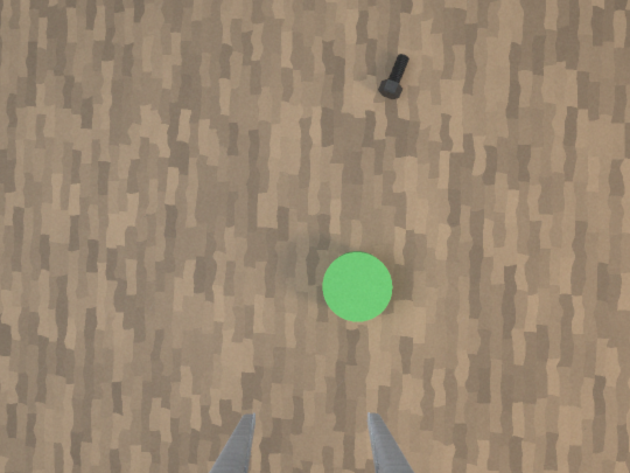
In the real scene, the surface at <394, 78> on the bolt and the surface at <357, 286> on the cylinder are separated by 16.3 centimeters, point to point.
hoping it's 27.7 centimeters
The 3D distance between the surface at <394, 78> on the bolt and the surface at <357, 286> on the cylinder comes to 16.3 centimeters.
